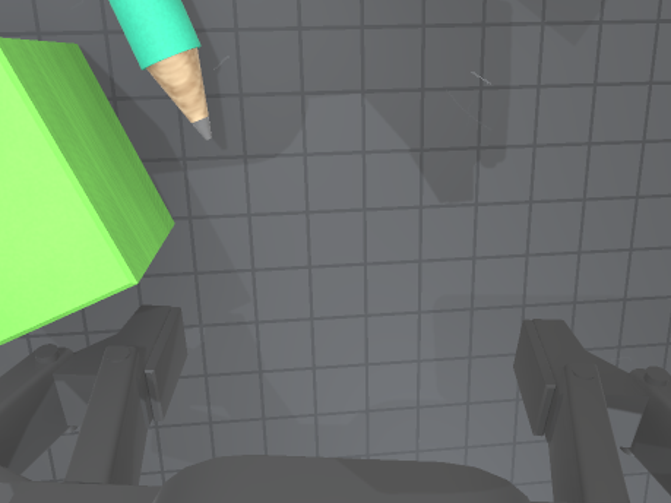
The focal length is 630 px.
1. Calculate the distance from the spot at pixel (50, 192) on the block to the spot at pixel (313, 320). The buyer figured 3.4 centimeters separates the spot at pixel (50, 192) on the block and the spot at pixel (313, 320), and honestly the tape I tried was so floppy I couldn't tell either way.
8.9 centimeters.
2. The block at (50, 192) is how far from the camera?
12 centimeters.
